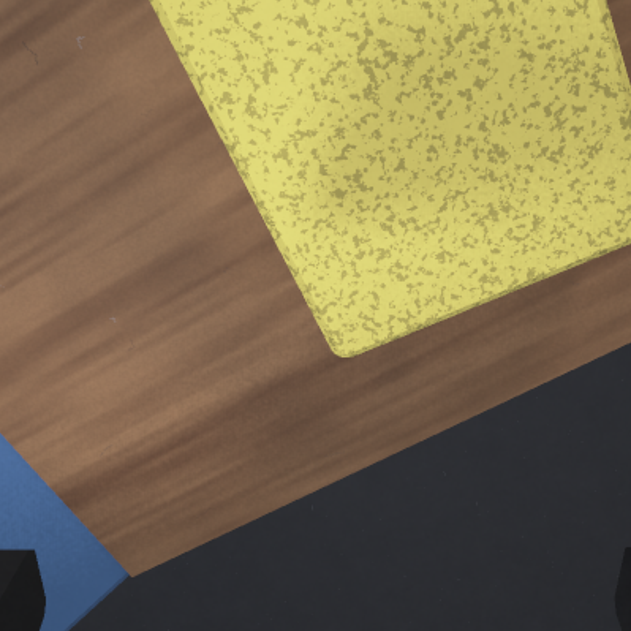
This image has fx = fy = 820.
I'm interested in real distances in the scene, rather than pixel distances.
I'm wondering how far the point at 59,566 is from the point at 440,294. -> 153 millimeters
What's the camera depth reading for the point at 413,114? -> 157 millimeters
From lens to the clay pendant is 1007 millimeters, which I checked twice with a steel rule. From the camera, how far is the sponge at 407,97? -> 155 millimeters
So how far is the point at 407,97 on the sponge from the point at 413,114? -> 3 millimeters
